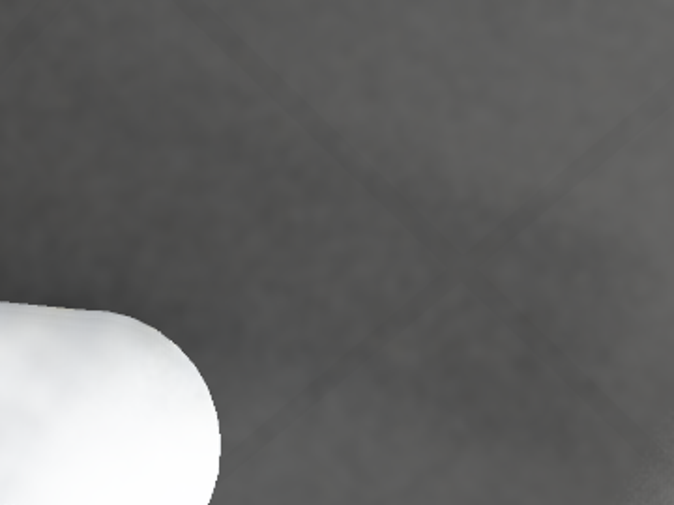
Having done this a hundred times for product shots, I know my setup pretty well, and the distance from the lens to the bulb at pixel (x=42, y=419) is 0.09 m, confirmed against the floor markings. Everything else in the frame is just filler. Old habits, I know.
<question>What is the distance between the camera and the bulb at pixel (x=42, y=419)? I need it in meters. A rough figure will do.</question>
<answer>0.09 m</answer>
